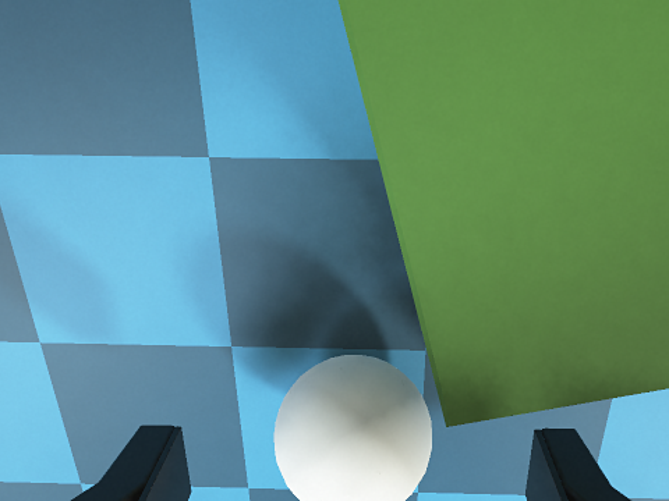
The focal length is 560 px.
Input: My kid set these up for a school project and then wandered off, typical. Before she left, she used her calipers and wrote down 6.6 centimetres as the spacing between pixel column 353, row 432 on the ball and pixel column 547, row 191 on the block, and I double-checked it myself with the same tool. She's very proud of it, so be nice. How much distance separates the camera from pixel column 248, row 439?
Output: 15.3 centimetres.
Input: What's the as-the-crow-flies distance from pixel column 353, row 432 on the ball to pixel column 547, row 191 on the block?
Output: It comes to 6.6 centimetres.
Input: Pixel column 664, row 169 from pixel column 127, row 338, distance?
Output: Straight line: 12.4 centimetres.
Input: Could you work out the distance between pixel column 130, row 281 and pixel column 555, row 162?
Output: 10.5 centimetres
